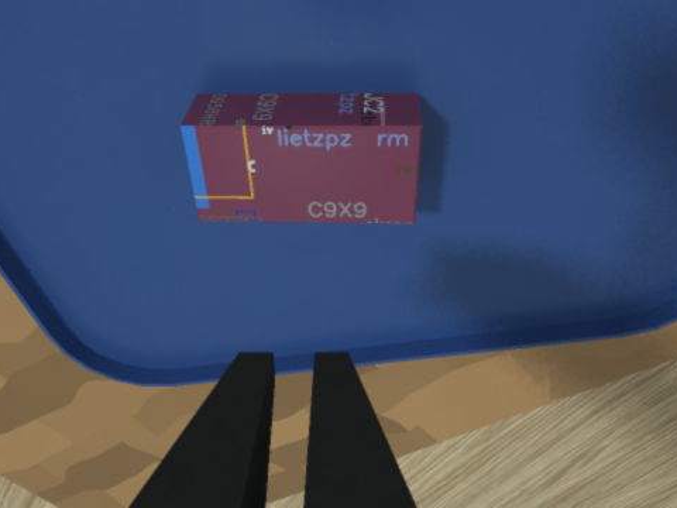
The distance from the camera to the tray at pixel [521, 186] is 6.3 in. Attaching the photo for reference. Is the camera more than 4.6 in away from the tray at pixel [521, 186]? Yep.
